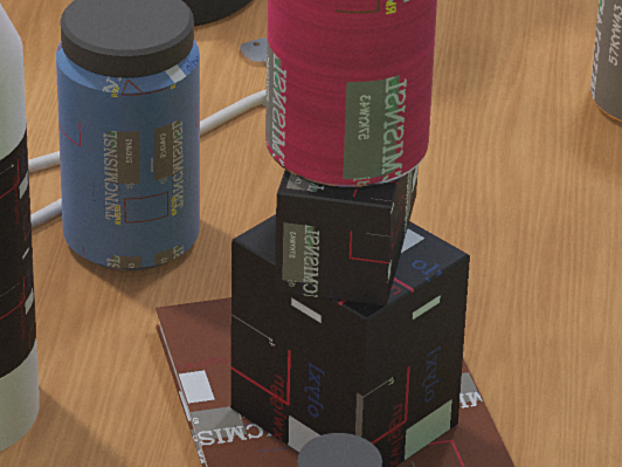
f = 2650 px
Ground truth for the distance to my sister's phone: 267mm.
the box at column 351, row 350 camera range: 1083mm
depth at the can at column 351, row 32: 1005mm
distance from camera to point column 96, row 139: 1214mm
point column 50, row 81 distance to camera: 1394mm
